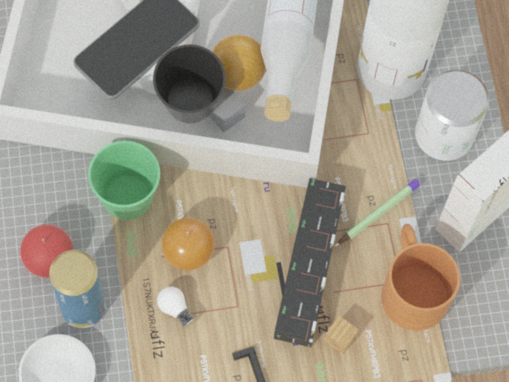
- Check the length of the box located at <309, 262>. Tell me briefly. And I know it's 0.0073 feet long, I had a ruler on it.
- It looks closer to 0.7 feet, so I'd double-check that 0.0073 feet.
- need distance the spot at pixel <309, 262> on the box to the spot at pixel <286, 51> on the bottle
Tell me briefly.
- It's about 0.8 feet.
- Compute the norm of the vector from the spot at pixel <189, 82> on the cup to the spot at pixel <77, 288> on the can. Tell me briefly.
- roughly 1.1 feet
